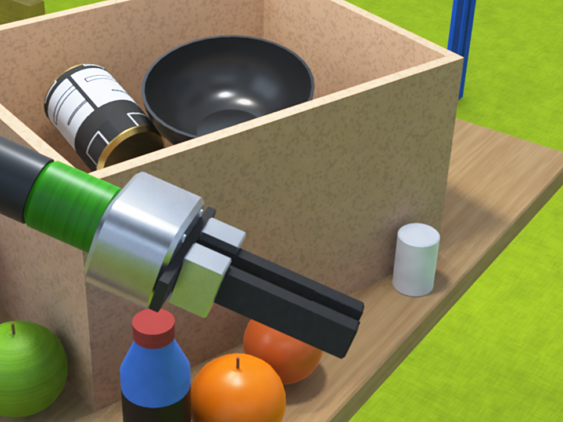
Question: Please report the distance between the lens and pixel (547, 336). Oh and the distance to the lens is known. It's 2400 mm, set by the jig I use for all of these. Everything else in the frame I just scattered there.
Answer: 2400 mm.

